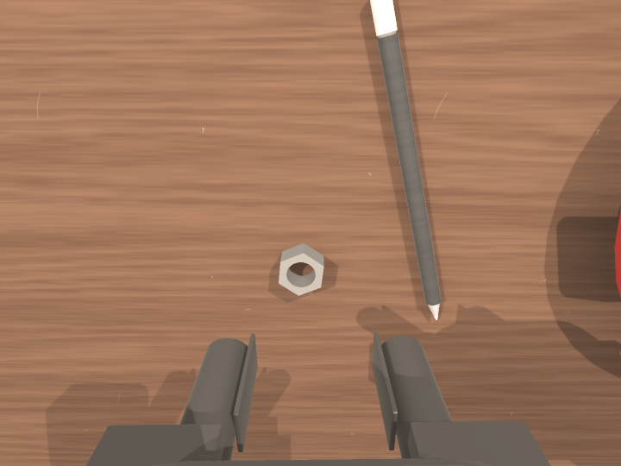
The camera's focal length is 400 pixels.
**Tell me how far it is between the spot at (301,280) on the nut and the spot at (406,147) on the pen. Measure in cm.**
7.6

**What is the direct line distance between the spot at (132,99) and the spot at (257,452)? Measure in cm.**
20.9

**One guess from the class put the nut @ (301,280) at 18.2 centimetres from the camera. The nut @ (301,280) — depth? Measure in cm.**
18.4

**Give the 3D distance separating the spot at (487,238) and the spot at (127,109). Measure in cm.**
16.3

